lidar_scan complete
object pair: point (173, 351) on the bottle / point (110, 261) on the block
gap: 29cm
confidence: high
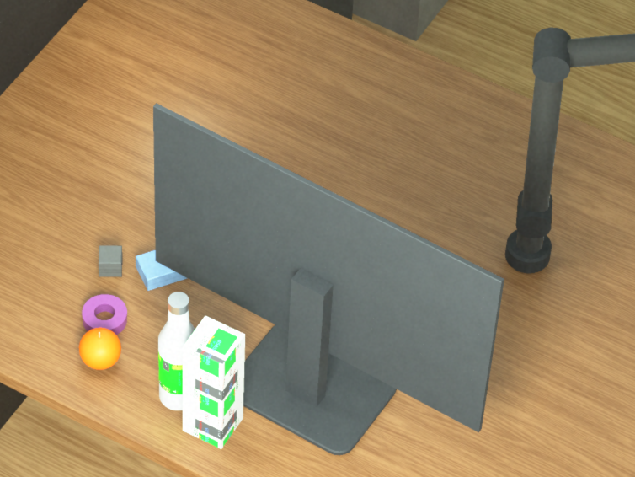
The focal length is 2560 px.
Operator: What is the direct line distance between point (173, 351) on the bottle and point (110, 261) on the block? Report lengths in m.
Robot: 0.29m
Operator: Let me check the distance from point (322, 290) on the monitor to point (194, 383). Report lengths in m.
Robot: about 0.24m
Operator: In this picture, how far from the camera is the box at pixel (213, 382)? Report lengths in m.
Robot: about 3.62m
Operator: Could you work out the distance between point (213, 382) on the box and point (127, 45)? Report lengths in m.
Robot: about 0.83m
